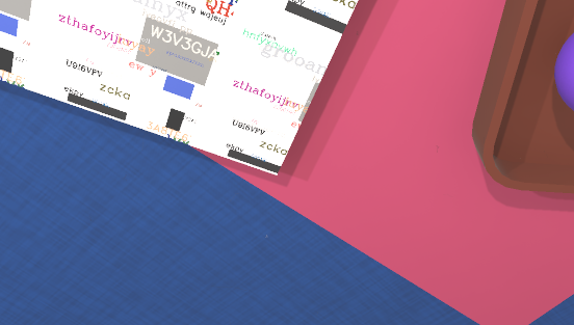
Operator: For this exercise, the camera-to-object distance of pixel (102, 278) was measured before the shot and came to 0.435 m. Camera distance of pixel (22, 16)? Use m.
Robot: 0.309 m.
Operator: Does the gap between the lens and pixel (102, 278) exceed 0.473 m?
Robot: Nope.
